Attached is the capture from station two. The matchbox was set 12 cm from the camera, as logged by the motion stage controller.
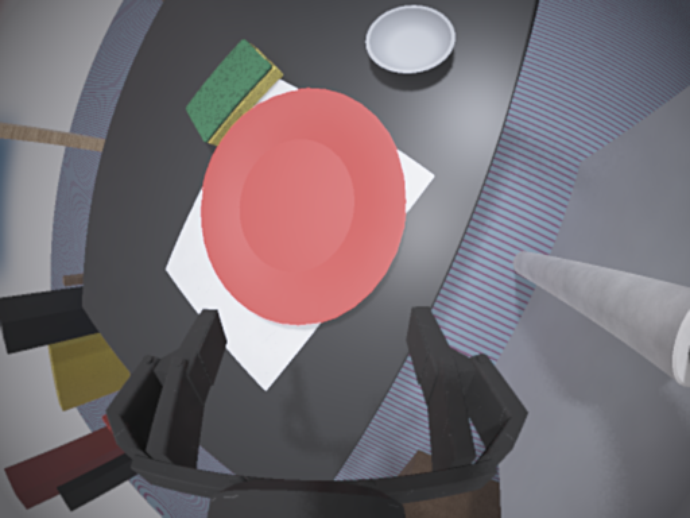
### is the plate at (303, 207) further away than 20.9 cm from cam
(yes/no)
Yes

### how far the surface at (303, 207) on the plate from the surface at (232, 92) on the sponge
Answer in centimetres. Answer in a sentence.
The Euclidean distance from the surface at (303, 207) on the plate to the surface at (232, 92) on the sponge measures 15.4 cm.

